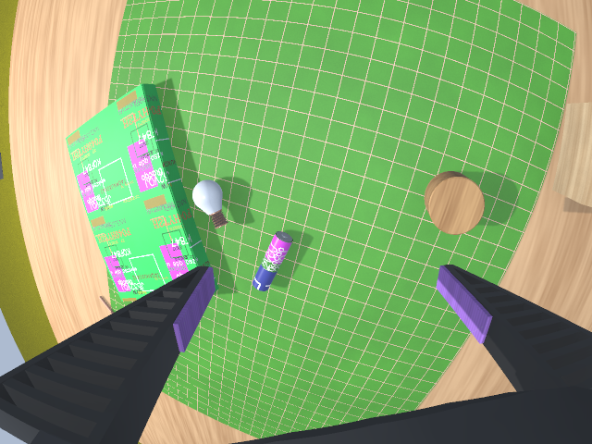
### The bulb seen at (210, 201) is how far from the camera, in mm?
220 millimetres

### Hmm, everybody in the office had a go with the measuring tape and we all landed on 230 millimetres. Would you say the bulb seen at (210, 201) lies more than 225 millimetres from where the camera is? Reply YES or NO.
YES

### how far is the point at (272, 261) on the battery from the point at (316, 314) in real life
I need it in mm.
66 millimetres

